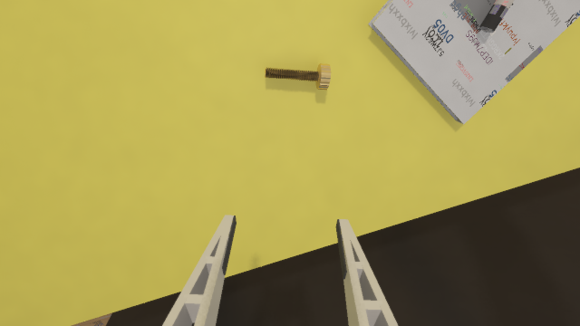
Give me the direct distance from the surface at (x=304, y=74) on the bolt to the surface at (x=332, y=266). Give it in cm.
58.8
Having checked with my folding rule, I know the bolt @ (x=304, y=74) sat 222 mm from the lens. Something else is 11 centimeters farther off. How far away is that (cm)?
33.2
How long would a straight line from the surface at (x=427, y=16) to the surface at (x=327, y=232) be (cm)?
21.5
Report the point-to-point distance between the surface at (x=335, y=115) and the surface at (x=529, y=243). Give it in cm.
64
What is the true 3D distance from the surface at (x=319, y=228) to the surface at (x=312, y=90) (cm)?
14.5
